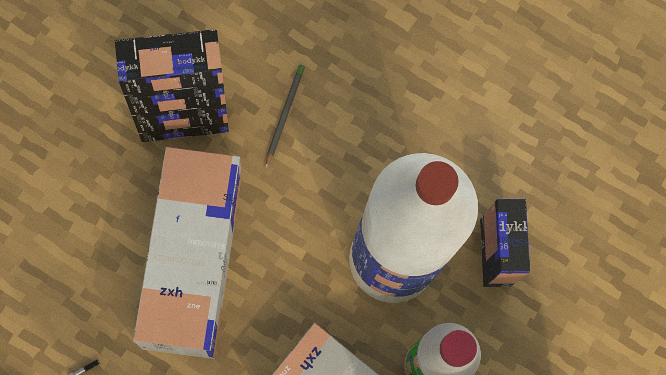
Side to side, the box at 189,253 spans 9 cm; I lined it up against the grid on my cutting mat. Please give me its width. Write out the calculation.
Actual span = 9.0 cm (as stated)
There's nothing to calculate: the width is 9.0 cm.
